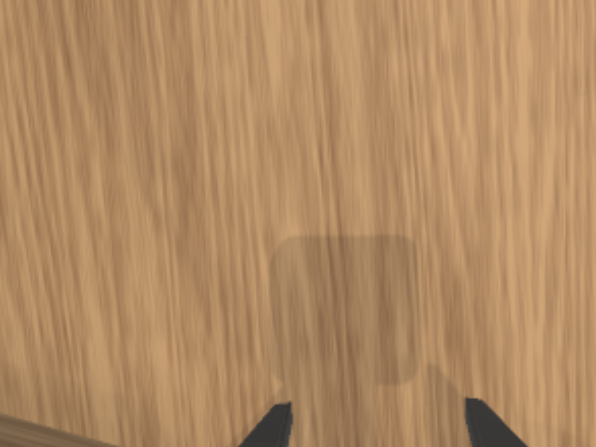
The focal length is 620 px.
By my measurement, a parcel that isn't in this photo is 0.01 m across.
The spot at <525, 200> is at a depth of 0.22 m.
